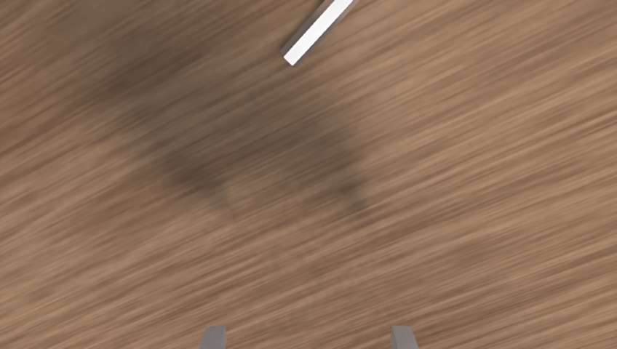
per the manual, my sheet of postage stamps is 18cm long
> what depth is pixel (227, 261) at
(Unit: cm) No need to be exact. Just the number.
21
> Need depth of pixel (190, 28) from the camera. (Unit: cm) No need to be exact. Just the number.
16
